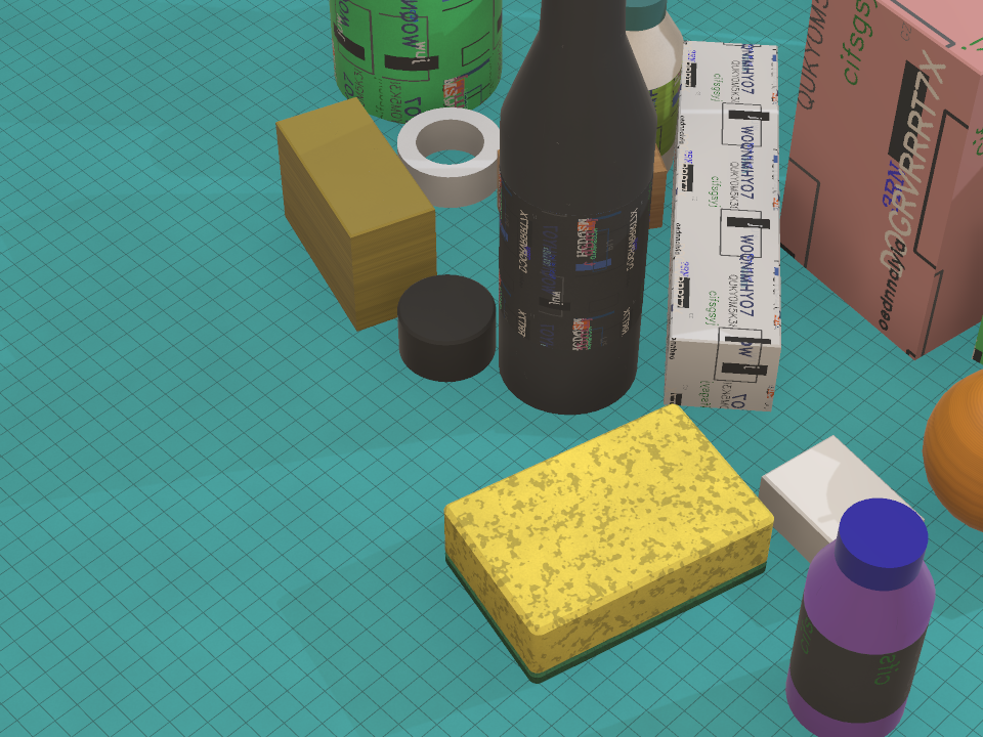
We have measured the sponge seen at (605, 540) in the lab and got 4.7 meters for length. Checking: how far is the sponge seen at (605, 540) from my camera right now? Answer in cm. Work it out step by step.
4.7 meters can't be right, so I'll go by the picture.
Real size ≈ 11.3 cm
Opposite edges: (475, 603), (737, 473)
Size in pixels = √((737 - 475)² + (603 - 473)²) = 292 px
Focal length ≈ 2000 px
Depth = focal length · real size / size in pixels = 2000 · 11.3 / 292 = 77.4 cm
